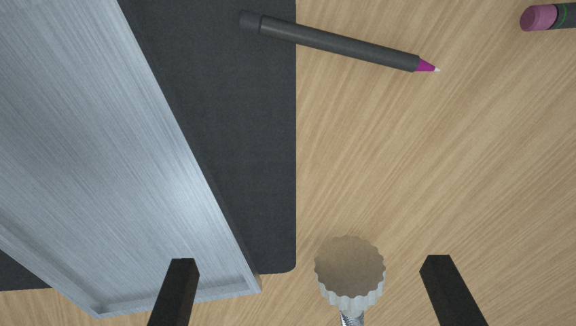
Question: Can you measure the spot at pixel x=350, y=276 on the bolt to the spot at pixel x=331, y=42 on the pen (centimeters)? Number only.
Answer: 14.5

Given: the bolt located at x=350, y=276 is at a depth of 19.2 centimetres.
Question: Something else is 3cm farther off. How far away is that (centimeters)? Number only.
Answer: 22.2

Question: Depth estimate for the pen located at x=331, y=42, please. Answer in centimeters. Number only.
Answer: 12.3

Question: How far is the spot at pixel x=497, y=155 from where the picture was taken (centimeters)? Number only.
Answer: 17.9

